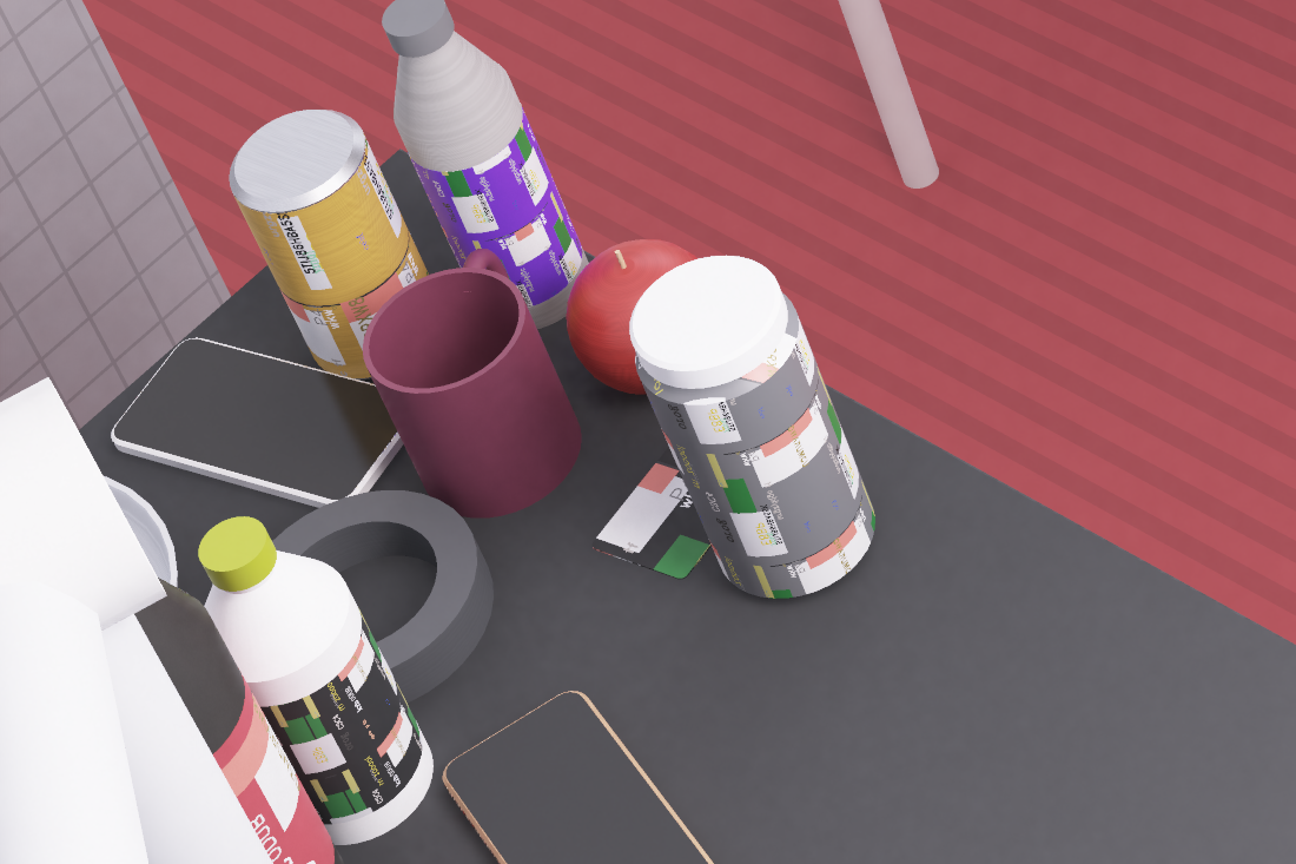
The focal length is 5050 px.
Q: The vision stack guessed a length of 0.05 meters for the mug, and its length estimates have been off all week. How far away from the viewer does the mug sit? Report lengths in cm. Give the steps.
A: Actual size ≈ 11.4 cm
Endpoints: (419, 280), (528, 506)
Apparent size = √((528 − 419)² + (506 − 280)²) = 251 px
Depth = focal length × actual size / apparent size = 5050 × 11.4 / 251 = 229.4 cm
